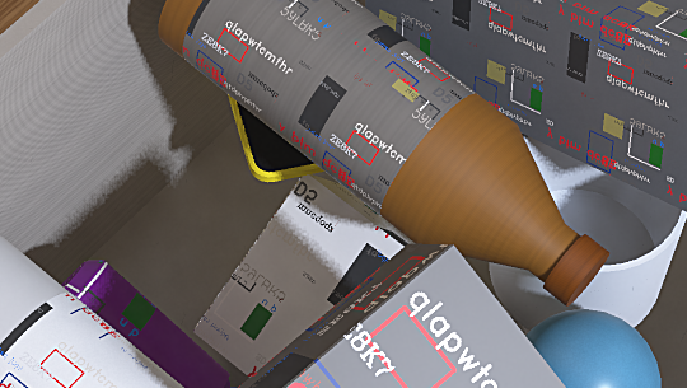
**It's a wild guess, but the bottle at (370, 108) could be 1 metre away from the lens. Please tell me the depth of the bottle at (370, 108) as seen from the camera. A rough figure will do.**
0.84 metres, roughly.

